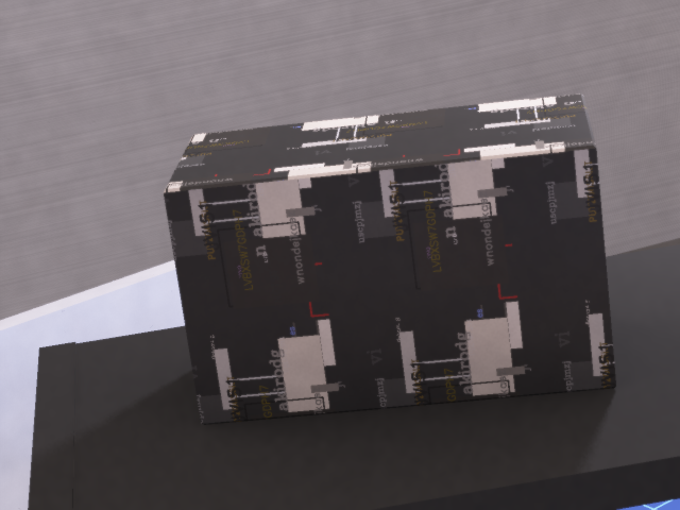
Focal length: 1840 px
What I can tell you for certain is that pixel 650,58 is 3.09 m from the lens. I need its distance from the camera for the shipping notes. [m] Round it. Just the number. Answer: 3.09
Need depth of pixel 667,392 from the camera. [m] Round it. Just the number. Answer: 0.42
